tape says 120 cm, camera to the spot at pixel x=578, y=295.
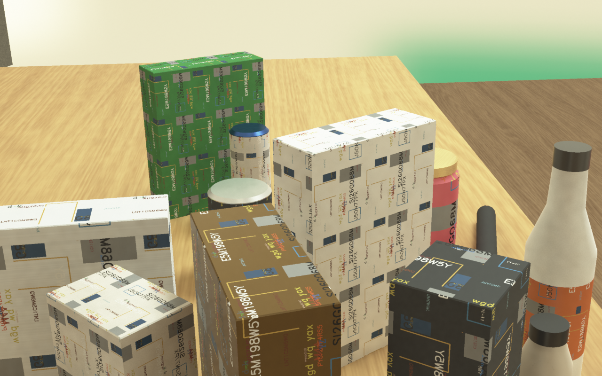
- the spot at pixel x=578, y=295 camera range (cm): 120
